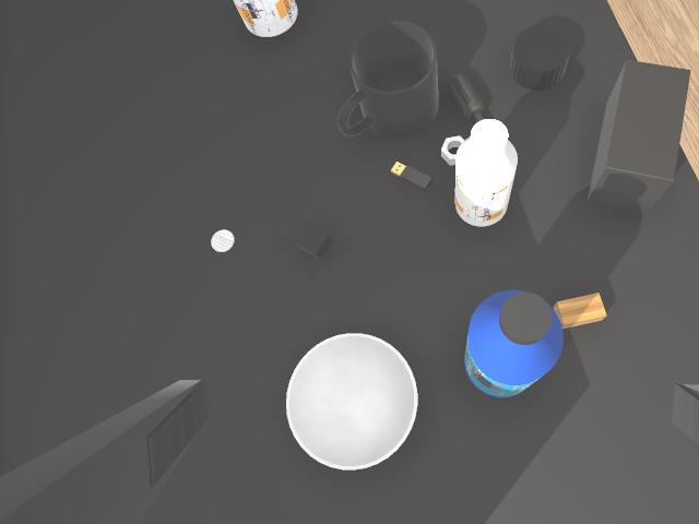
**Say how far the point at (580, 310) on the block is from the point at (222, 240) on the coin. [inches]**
14.4 inches

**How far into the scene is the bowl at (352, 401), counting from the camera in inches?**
20 inches

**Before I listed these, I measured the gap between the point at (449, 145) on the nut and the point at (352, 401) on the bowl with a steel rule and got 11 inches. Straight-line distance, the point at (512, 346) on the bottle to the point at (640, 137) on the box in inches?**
10.3 inches

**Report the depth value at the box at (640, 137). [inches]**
18.5 inches

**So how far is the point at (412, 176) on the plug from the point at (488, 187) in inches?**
4.8 inches

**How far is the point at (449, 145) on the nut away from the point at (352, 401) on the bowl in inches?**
11 inches

